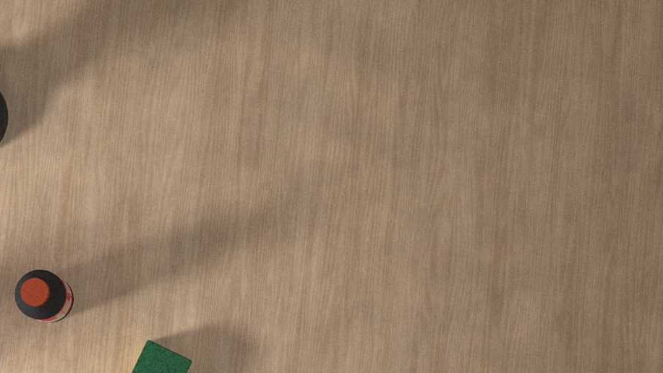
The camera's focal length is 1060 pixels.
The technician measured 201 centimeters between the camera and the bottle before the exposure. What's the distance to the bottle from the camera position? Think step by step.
Depth = 201.0 cm (your figure)
No estimate is needed, so the answer is 201.0 cm.
